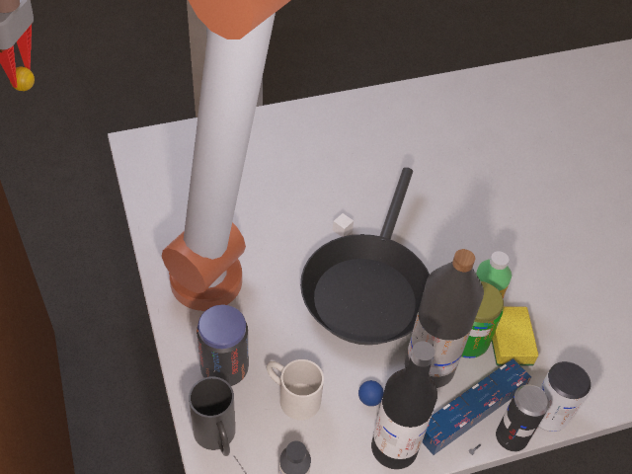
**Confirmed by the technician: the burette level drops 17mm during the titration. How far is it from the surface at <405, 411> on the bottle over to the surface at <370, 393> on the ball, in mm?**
188mm.

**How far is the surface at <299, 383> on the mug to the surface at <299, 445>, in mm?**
188mm.

